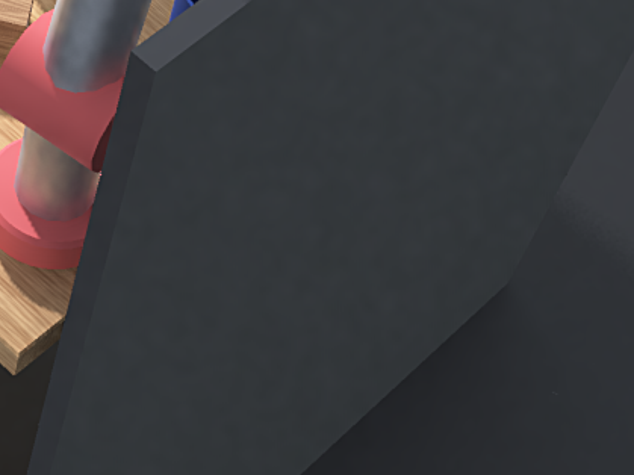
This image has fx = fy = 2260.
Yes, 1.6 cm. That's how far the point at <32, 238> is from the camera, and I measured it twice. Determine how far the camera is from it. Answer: About 1.65 meters, going by the photo. Is 1.6 cm a typo?
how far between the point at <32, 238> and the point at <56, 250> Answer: about 0.02 meters
